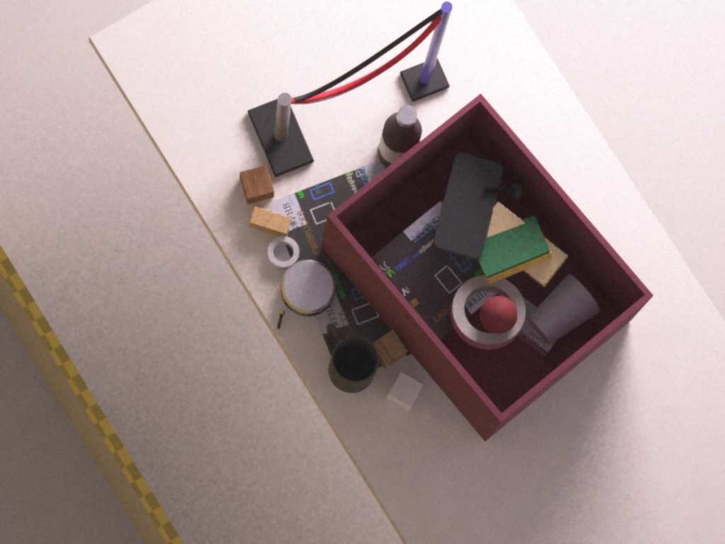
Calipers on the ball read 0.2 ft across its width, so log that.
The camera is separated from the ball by 13.8 ft.
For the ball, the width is 0.2 ft.
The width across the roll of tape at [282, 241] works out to 0.2 ft.
